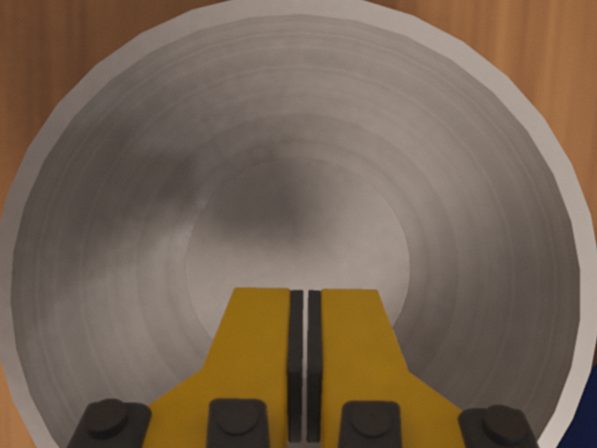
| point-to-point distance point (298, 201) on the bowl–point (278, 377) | 2 in. |
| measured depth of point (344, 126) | 4 in. |
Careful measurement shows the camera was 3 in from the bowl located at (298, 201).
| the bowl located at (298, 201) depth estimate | 3 in. |
